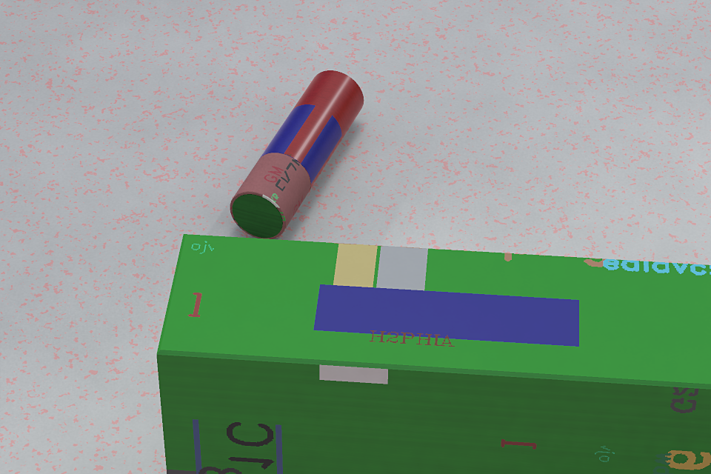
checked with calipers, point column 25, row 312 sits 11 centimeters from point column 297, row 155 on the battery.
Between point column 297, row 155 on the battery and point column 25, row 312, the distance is 11 centimeters.
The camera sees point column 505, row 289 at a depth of 54.2 centimeters.
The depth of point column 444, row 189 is 72.7 centimeters.
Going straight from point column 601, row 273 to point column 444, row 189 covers 18.5 centimeters.
